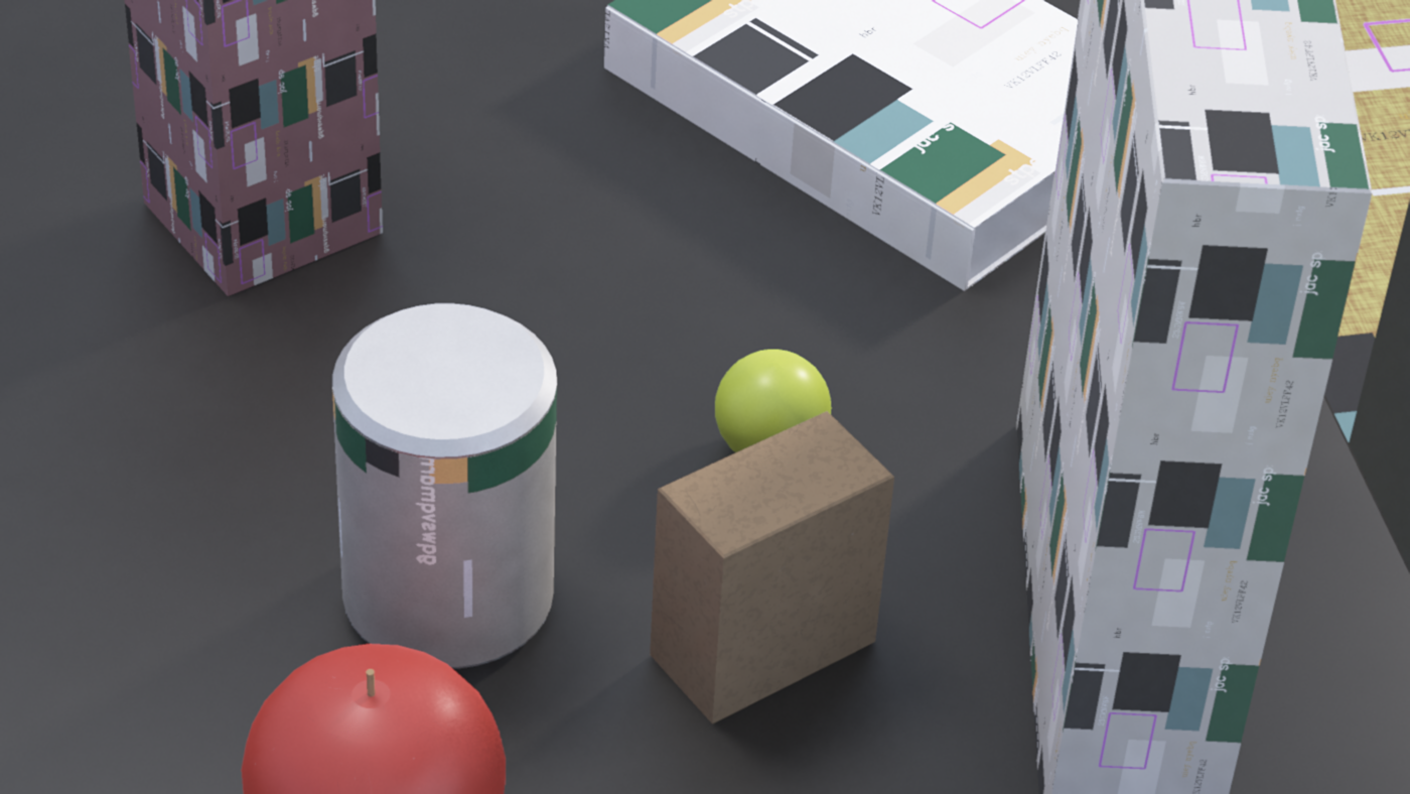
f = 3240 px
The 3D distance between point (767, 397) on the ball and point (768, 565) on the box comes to 11.6 cm.
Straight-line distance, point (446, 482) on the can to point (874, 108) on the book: 33 cm.
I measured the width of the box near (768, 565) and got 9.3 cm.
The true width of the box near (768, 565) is 9.3 cm.
